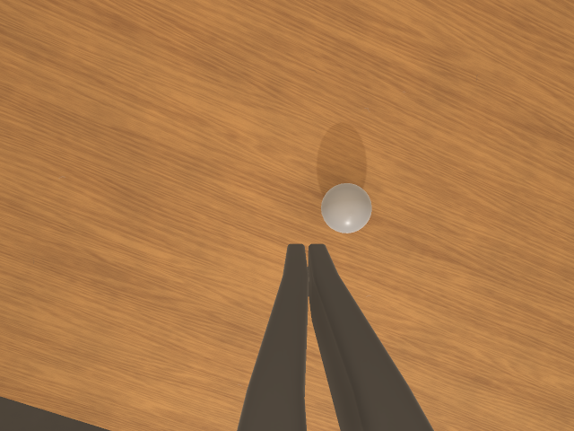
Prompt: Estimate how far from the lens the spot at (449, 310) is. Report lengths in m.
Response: 0.339 metres.

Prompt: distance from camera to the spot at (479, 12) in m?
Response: 0.268 metres.

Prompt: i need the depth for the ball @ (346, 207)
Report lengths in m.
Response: 0.267 metres.

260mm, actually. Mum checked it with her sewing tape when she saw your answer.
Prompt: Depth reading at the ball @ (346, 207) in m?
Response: 0.26 metres.

